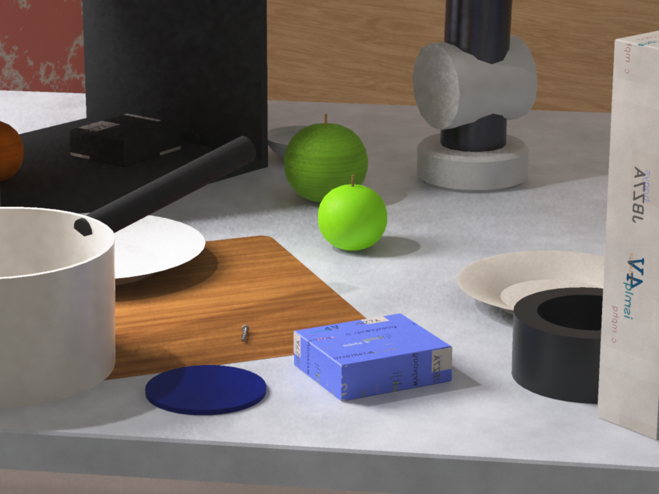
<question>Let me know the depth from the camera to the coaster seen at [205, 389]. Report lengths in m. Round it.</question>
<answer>1.4 m.</answer>
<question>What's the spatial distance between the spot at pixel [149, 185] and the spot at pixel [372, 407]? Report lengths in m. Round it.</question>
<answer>0.3 m.</answer>
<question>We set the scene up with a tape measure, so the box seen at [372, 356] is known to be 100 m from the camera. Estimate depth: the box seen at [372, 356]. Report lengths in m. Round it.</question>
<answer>About 1.4 m, going by the photo. Is 100 m a typo?</answer>
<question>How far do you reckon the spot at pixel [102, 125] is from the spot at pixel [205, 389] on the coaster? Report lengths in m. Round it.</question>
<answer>0.6 m.</answer>
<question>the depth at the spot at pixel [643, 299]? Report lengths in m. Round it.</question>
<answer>1.3 m.</answer>
